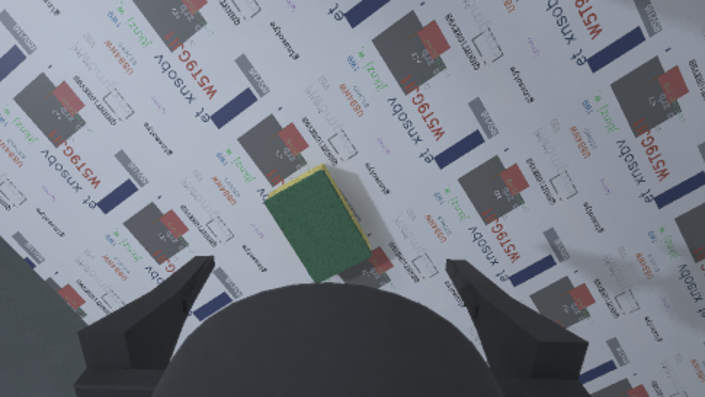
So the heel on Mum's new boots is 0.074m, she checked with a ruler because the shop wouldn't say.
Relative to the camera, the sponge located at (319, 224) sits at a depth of 0.349m.
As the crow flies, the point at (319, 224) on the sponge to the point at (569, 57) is 0.27m.
